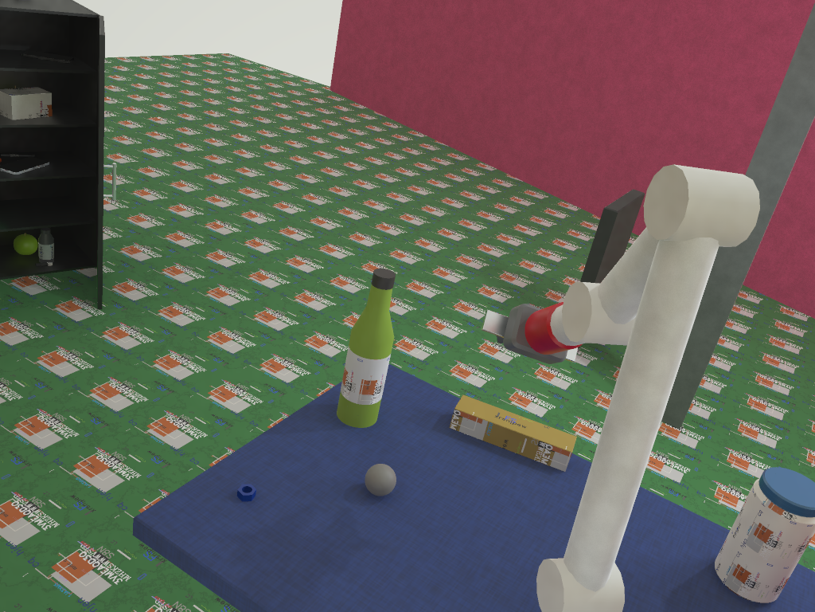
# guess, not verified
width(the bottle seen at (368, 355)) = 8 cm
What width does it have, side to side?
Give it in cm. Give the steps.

Depth ≈ 102.7 cm
Edges: (348, 344), (391, 351)
Apparent size = √((391 - 348)² + (351 - 344)²) = 44 px
Focal length ≈ 750 px
Actual size = depth × apparent size / focal length = 102.7 × 44 / 750 = 6.0 cm
